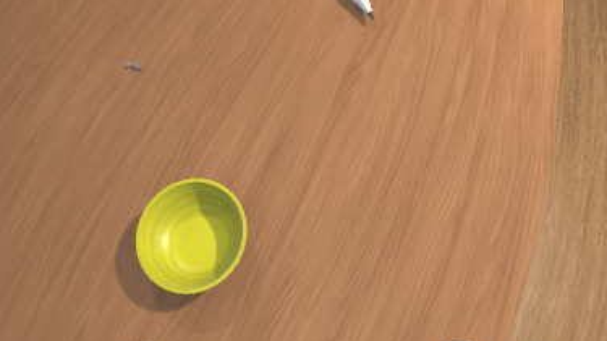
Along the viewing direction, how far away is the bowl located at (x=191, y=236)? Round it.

0.33 metres

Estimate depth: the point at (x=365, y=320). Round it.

0.29 metres

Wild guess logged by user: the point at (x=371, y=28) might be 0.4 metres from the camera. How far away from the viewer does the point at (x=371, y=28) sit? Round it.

0.41 metres

